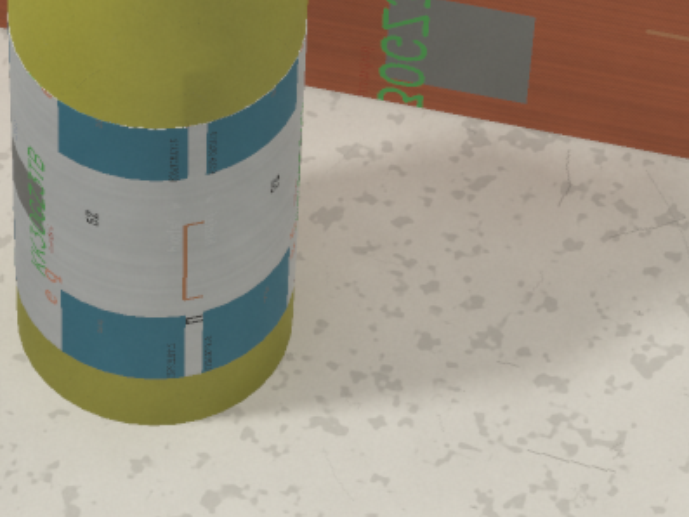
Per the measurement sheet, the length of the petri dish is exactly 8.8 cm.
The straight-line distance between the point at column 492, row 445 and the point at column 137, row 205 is 9.6 cm.
